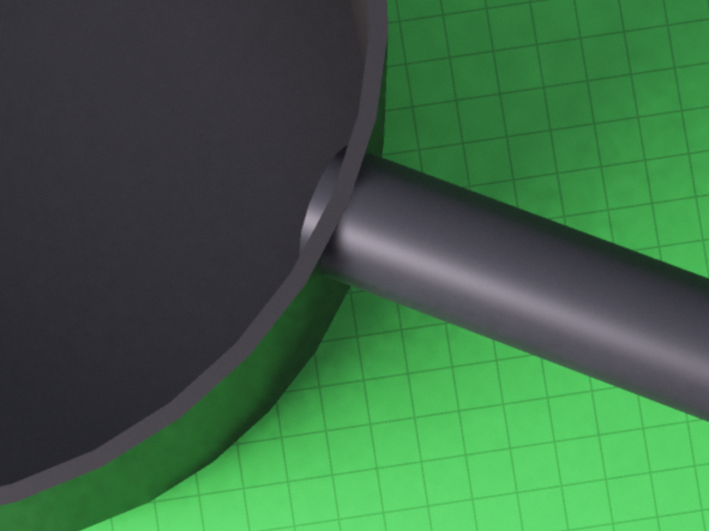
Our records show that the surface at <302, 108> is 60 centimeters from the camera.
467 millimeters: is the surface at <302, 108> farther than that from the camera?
Yes.
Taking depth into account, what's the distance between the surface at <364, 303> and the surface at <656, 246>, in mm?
About 54 millimeters.
